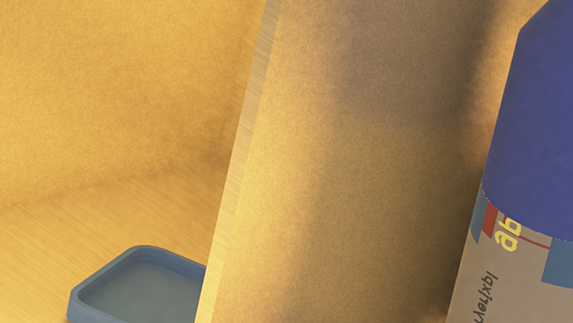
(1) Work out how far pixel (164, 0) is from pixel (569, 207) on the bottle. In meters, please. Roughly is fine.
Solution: 0.3 m
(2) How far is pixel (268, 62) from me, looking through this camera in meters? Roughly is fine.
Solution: 1.9 m
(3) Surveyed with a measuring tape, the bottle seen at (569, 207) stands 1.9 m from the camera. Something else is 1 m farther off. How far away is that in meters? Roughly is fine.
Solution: 2.9 m
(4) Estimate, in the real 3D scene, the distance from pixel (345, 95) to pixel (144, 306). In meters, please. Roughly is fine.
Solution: 0.2 m
